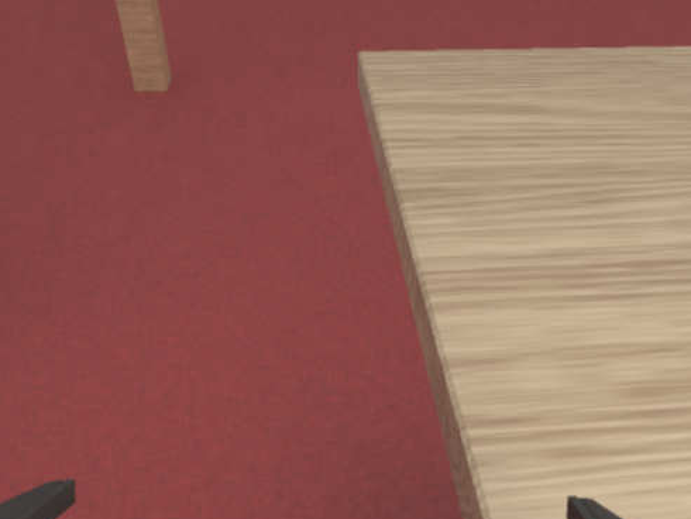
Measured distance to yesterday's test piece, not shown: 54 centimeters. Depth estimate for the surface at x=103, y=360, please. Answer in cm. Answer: 128.4
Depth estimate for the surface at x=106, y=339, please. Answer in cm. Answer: 133.5
